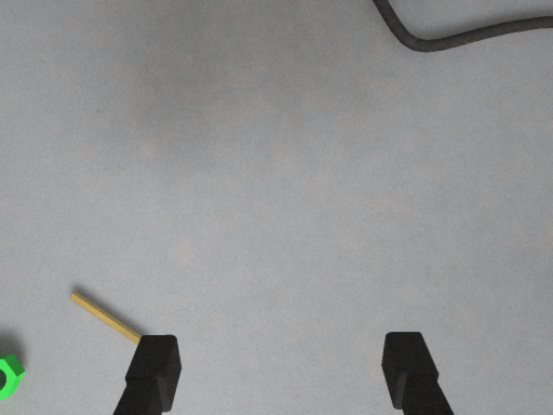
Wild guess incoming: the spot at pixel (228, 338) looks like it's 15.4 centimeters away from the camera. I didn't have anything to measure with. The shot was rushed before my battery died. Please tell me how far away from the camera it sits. 19.6 centimeters.
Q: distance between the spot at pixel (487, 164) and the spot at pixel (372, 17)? 10.3 centimeters.
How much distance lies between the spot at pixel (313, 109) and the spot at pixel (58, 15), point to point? 13.1 centimeters.
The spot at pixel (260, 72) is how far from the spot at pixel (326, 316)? 12.8 centimeters.
